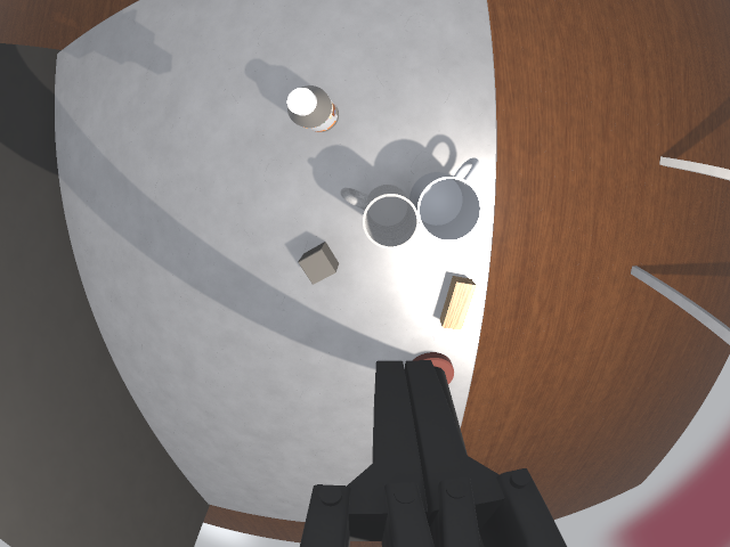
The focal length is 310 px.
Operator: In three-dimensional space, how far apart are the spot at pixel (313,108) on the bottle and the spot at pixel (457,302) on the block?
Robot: About 35.4cm.
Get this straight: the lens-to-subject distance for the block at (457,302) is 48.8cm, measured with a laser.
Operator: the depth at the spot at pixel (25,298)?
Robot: About 35.6cm.
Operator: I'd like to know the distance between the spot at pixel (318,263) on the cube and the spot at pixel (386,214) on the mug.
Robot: About 12.6cm.
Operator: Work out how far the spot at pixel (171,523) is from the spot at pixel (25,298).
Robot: About 88.3cm.
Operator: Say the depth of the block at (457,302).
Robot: 48.8cm.
